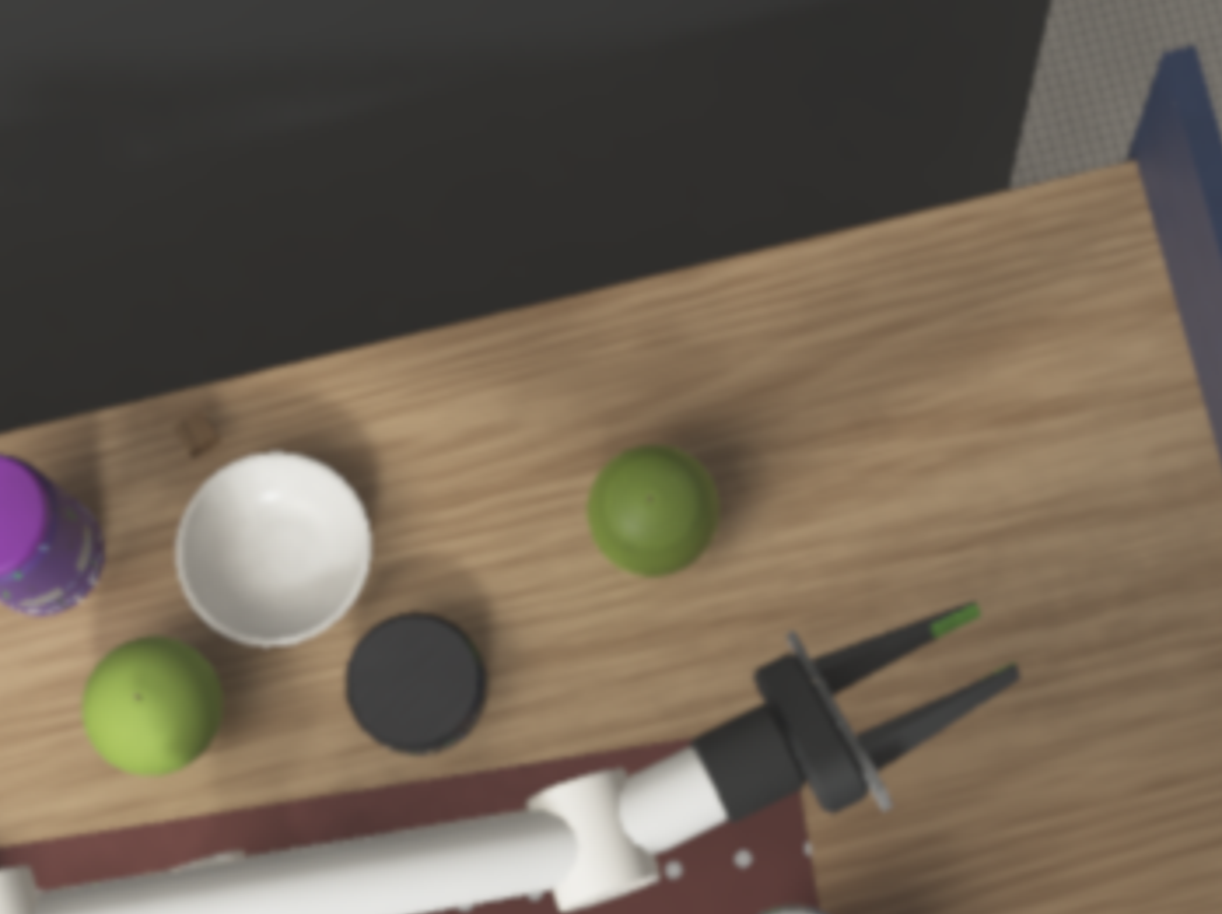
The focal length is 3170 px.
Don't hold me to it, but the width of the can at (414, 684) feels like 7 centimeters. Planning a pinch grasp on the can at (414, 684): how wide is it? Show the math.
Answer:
Distance ≈ 190.8 cm
Edge pixels: (366, 734), (465, 635)
Apparent size = √((465 − 366)² + (734 − 635)²) = 140 px
Actual size = distance × apparent size ÷ focal length = 190.8 × 140 ÷ 3170 = 8.4 cm
